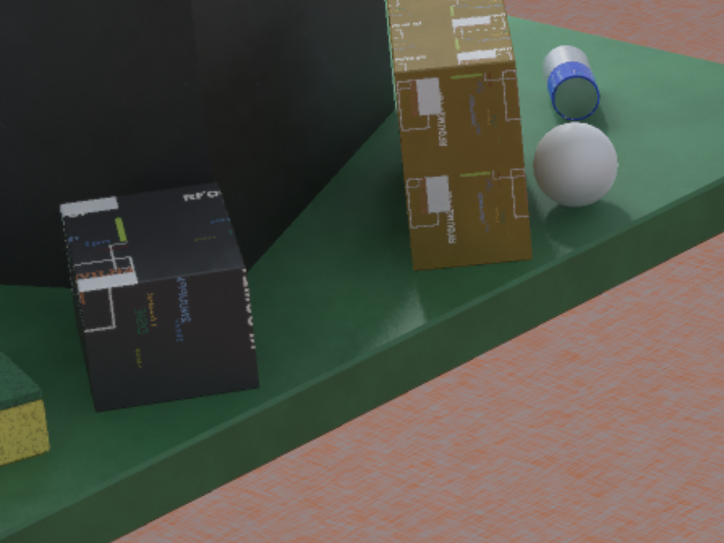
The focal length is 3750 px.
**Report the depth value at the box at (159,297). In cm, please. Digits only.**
172

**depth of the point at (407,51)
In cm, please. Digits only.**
184

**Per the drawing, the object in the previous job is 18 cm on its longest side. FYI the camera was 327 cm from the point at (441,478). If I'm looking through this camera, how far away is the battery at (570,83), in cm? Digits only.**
201

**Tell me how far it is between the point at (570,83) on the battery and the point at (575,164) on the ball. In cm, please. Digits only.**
14

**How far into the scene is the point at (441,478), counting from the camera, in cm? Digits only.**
327

